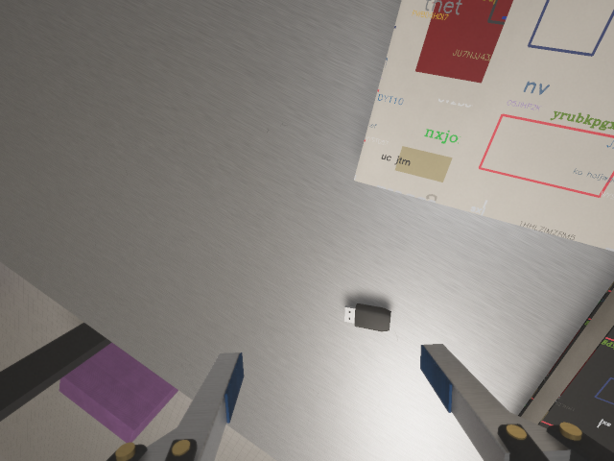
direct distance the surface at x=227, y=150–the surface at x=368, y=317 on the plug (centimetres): 17.8
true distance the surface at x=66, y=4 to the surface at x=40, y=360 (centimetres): 111.2
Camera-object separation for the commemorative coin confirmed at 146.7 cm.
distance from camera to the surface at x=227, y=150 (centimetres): 24.4
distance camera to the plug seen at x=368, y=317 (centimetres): 23.9
